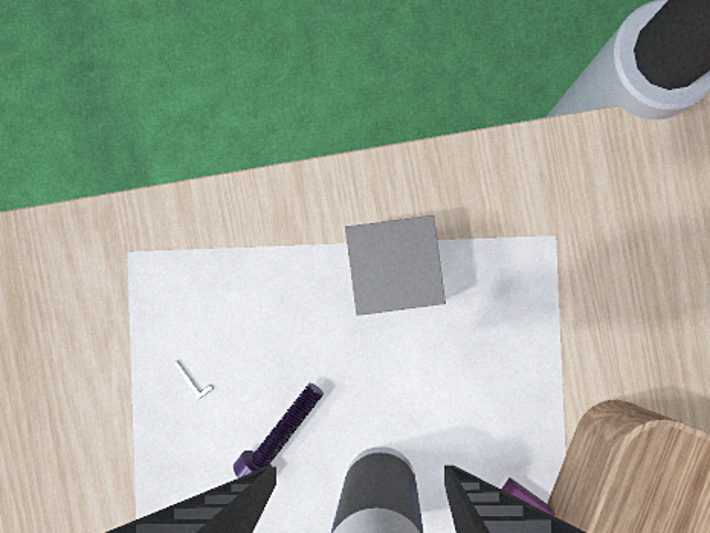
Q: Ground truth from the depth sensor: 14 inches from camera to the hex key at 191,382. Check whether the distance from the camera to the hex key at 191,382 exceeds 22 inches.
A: no
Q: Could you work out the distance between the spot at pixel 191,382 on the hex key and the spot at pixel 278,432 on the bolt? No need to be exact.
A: I get 3 inches.
